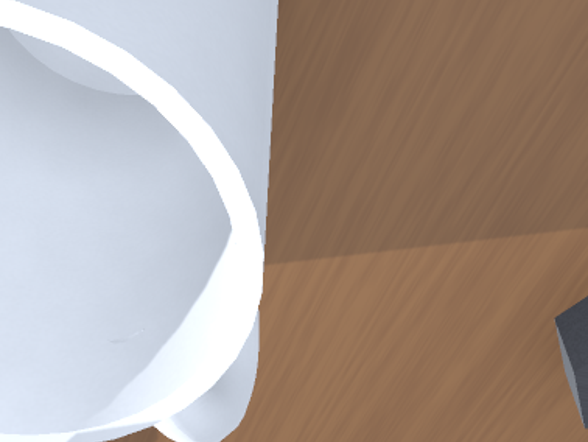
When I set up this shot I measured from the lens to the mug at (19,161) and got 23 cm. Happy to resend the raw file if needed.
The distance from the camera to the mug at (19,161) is 23 cm.
